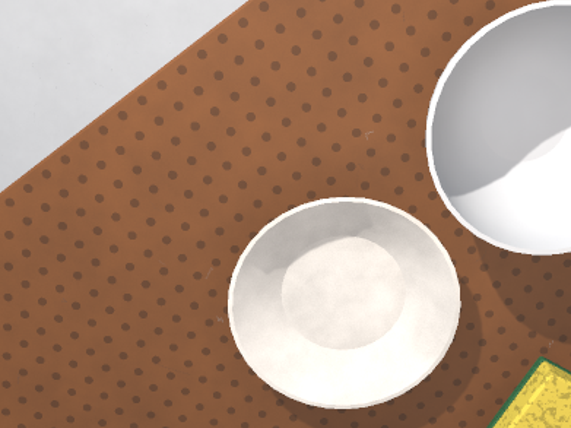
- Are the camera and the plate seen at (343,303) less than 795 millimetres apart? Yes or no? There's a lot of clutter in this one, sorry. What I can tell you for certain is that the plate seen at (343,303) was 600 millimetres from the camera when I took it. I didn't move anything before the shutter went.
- yes
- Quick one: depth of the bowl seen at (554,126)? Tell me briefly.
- 534 millimetres.
